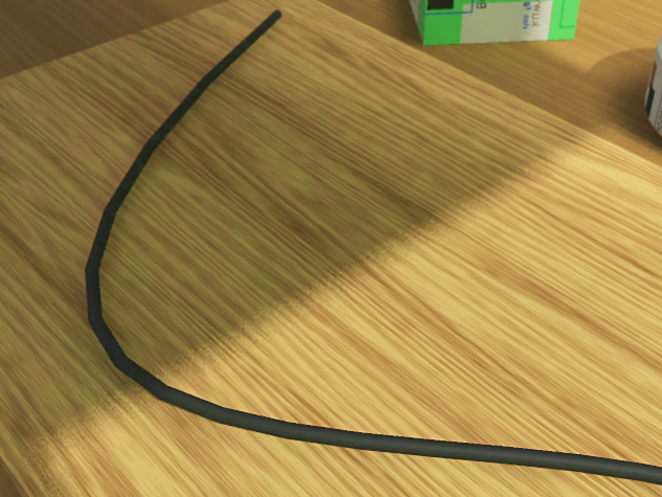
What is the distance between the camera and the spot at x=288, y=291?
289 mm
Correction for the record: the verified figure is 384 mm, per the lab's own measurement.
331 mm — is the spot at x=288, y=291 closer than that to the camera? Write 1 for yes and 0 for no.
0
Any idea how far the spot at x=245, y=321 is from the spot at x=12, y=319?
94 mm
